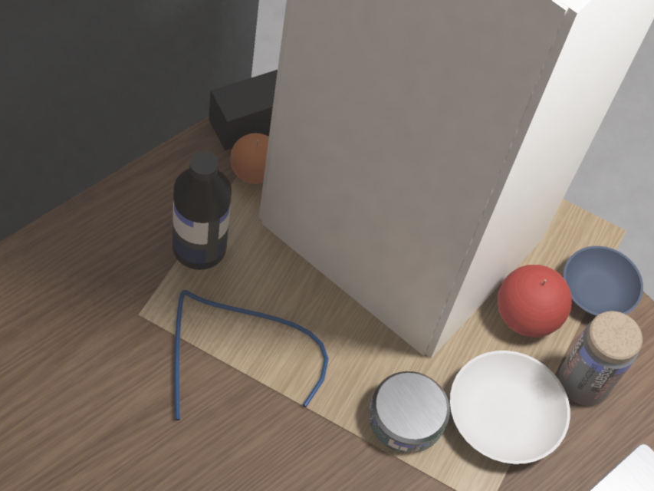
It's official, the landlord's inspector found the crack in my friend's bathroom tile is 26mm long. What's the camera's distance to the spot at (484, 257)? 1318mm.
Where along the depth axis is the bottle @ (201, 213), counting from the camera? 1388mm.
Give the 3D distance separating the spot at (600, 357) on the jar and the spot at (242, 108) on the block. 509mm.
